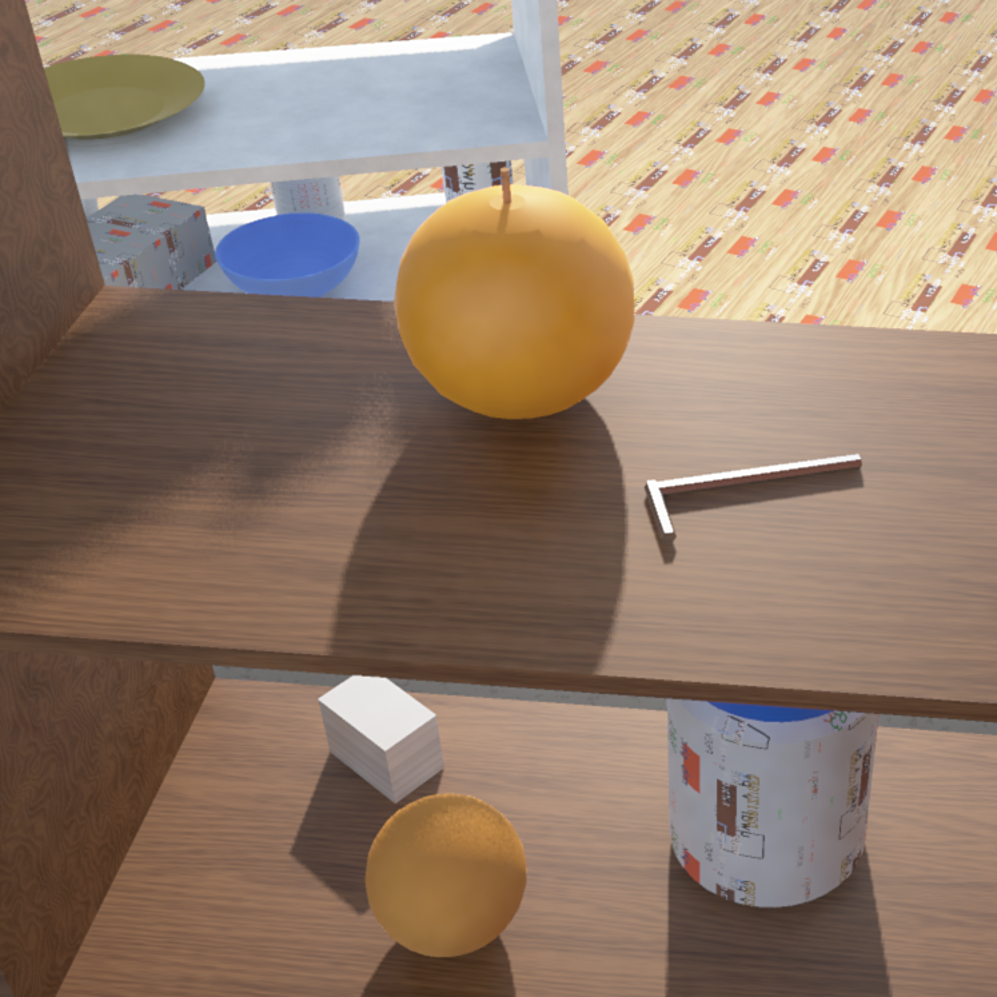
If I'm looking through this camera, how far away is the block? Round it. 59 cm
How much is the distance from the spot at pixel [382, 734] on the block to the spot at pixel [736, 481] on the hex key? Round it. 22 cm
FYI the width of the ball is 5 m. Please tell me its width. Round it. 5 m can't be right. It looks like about 5 cm.
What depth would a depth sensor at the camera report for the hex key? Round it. 44 cm
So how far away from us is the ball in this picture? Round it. 51 cm
